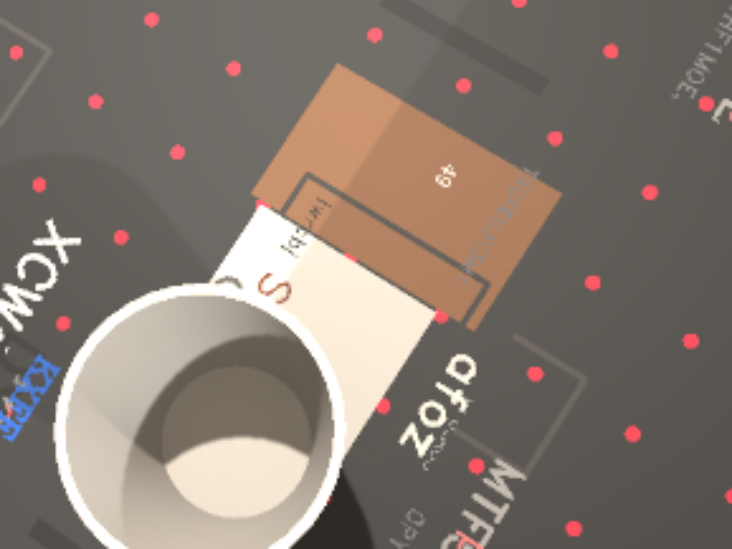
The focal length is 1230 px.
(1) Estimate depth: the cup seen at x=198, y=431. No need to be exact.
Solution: That's 41 centimeters.
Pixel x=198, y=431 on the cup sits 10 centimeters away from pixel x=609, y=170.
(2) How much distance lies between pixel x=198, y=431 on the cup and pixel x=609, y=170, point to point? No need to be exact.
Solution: I get 10 centimeters.
